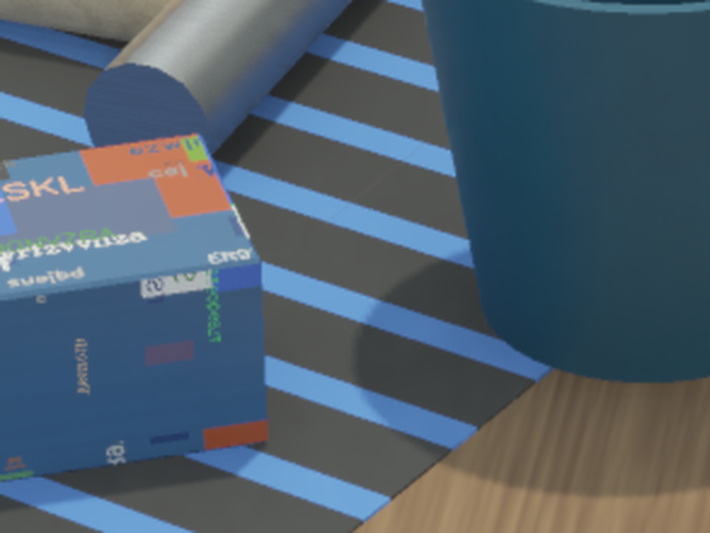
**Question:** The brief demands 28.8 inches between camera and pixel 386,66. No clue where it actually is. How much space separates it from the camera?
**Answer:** 40.1 inches

